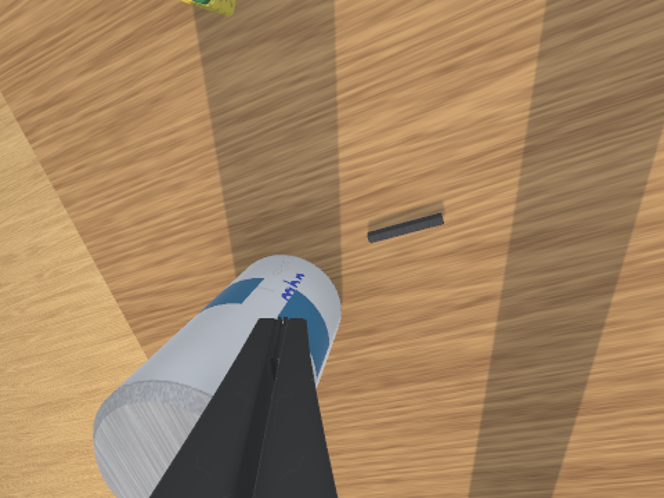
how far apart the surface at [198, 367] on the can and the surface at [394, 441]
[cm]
18 cm
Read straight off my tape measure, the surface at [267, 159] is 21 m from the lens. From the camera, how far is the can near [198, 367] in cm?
12.4 cm
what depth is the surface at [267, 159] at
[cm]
About 20.9 cm, going by the photo. Is 21 m a typo?
